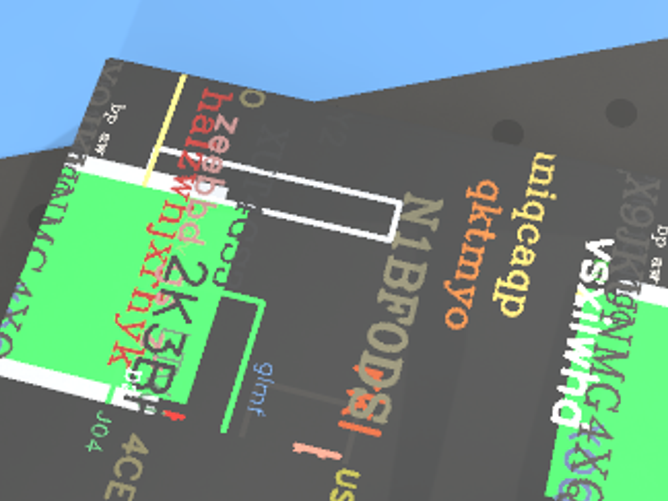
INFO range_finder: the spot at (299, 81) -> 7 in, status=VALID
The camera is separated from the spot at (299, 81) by 7 in.
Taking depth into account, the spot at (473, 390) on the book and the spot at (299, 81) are 4 in apart.
